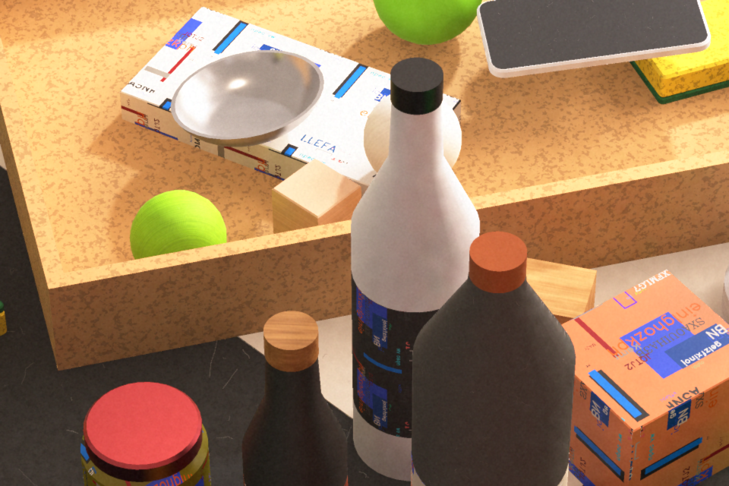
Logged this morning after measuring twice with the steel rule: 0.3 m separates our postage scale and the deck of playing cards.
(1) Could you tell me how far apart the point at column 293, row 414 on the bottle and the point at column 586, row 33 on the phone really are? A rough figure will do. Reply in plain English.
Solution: About 0.5 m apart.
